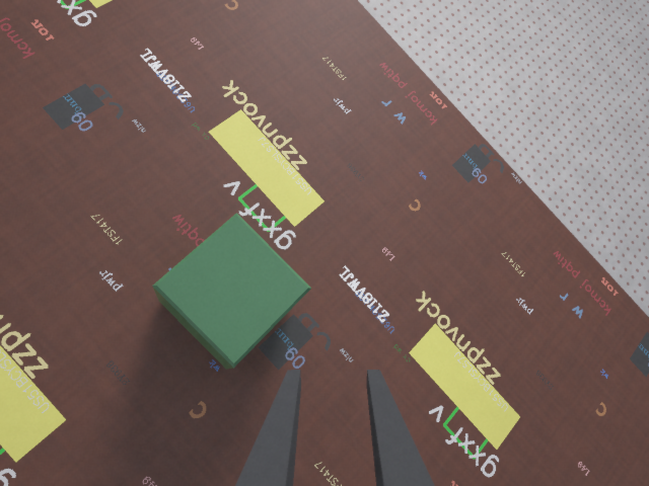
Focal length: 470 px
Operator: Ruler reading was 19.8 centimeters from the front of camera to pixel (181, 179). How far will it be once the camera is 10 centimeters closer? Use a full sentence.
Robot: It works out to 9.8 centimeters.
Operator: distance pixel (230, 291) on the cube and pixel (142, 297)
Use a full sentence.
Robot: Measured in 3D, the distance from pixel (230, 291) on the cube to pixel (142, 297) is 4.8 centimeters.
